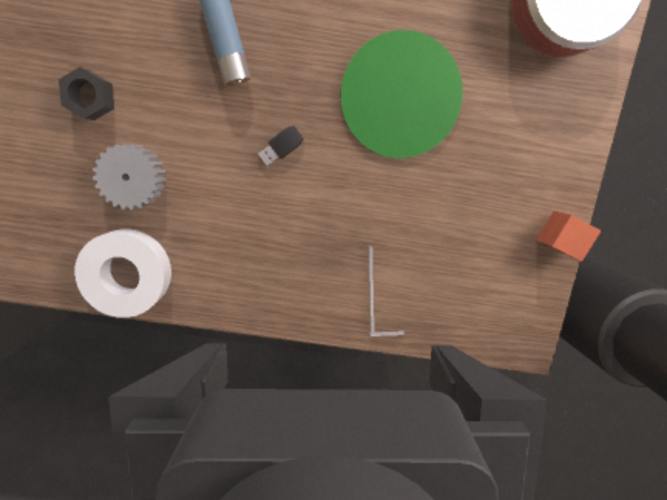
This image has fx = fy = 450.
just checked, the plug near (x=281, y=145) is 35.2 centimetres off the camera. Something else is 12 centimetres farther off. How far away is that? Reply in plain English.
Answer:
That would be 47.2 centimetres.
